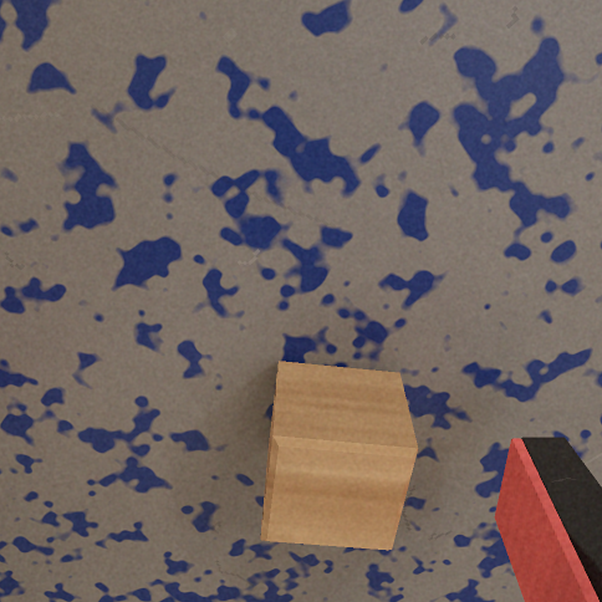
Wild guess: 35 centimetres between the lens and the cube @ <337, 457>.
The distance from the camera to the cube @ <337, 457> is 8.6 centimetres.
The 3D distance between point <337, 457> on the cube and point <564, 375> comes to 4.6 centimetres.
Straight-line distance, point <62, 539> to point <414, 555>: 7.2 centimetres.
